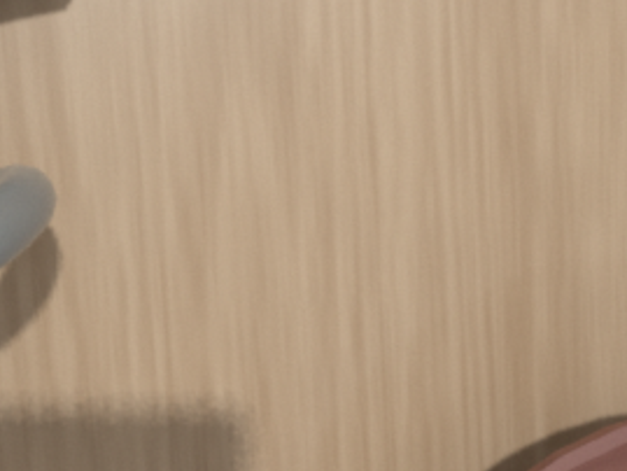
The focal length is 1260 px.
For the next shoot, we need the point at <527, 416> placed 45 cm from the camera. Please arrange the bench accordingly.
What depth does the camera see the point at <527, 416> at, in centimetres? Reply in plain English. I'd say 26.3 cm.
